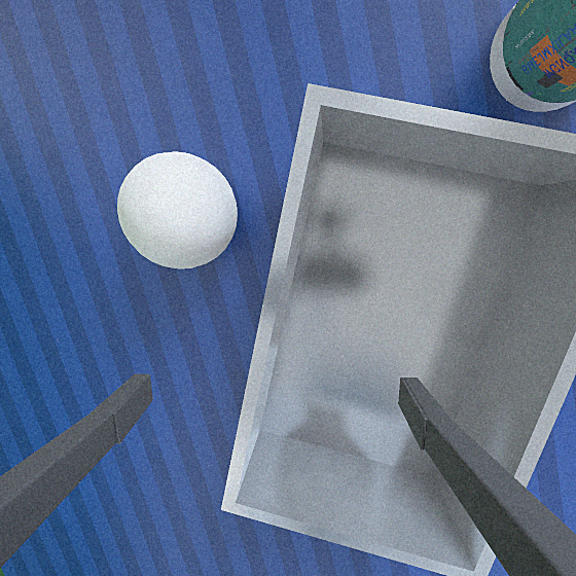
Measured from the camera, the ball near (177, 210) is 16.6 cm away.
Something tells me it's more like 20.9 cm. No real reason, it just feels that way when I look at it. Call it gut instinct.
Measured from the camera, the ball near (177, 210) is 16.6 cm away.
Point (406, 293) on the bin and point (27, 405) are 31.7 cm apart.
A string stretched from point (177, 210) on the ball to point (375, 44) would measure 15.4 cm.
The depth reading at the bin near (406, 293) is 22.1 cm.
